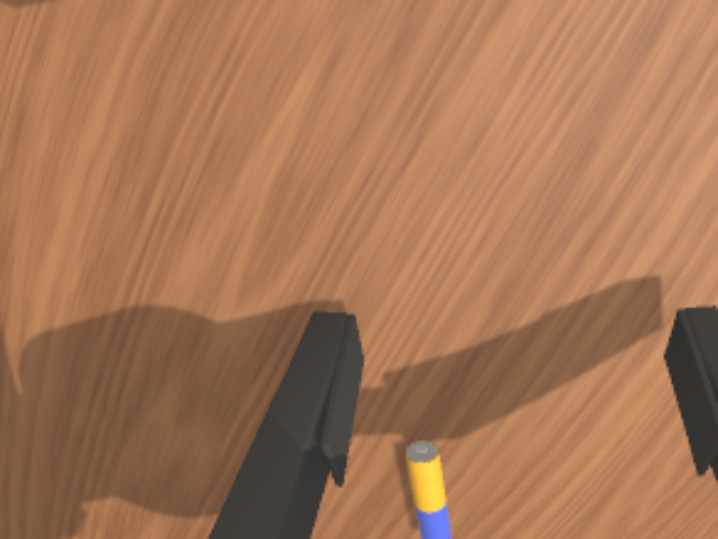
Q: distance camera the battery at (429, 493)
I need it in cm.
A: 18 centimetres
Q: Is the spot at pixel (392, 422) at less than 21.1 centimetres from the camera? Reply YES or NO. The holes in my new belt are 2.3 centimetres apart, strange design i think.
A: YES
